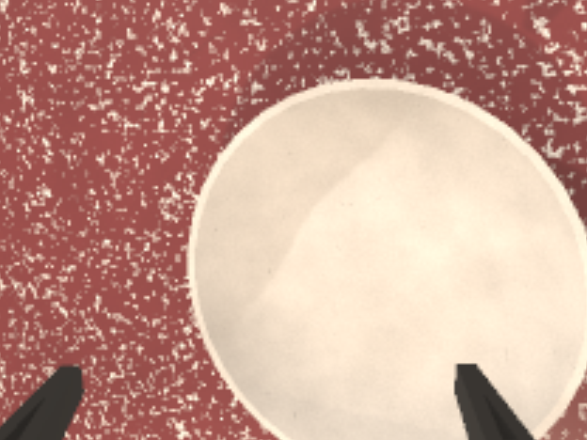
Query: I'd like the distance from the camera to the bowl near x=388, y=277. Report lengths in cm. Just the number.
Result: 23.8
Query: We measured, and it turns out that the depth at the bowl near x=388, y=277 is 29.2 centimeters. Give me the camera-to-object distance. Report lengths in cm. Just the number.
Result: 29.2
